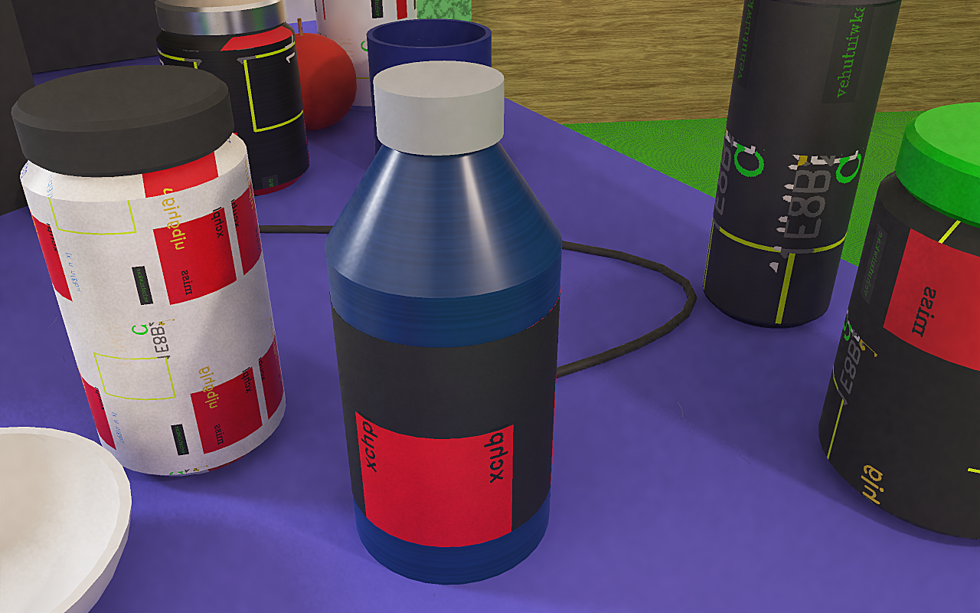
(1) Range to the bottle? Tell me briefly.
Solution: The depth is 0.195 metres.
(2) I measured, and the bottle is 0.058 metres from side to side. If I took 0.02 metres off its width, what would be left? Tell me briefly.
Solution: It works out to 0.038 metres.
